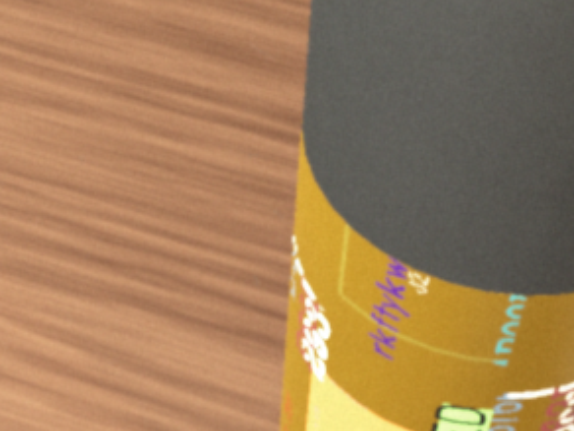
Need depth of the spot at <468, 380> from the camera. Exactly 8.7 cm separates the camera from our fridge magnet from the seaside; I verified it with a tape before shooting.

Maybe 24.9 cm.

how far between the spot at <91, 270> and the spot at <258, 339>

Approximately 5.8 cm.

